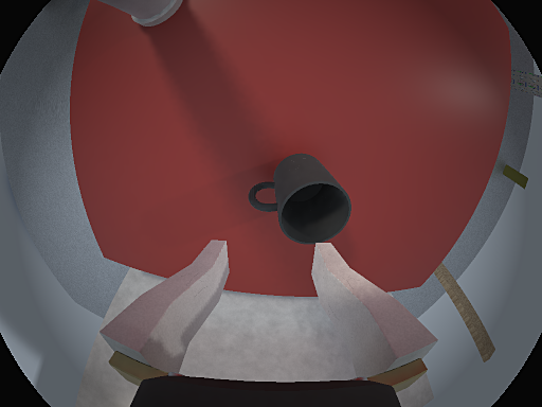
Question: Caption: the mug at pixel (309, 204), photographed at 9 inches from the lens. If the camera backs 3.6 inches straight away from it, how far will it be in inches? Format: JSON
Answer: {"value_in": 12.6}

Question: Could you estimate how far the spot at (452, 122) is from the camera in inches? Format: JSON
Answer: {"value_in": 7.1}

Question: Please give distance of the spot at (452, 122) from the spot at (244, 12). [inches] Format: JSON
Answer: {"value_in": 13.3}

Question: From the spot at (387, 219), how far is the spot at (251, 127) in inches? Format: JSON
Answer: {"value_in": 10}

